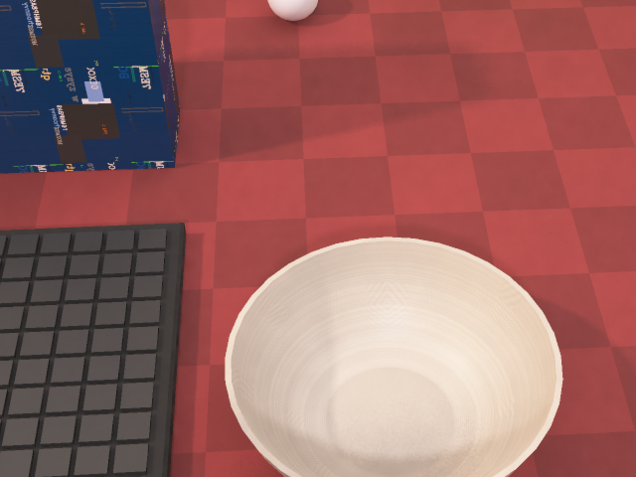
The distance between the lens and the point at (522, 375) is 21.1 inches.
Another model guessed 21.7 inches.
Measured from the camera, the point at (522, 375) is 21.1 inches away.
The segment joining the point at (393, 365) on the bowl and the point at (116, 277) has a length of 6.6 inches.
